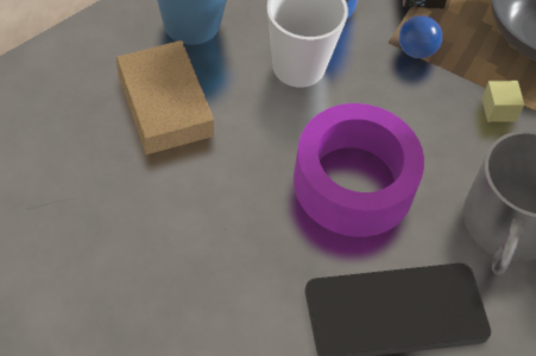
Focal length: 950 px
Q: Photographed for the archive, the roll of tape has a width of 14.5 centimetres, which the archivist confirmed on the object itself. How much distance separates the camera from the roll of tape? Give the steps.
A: Real span = 14.5 cm (as stated)
Opposite edges: (297, 159), (420, 180)
Span in pixels = √((420 - 297)² + (180 - 159)²) = 125 px
Depth = focal length · real span / span in pixels = 950 · 14.5 / 125 = 110.2 cm
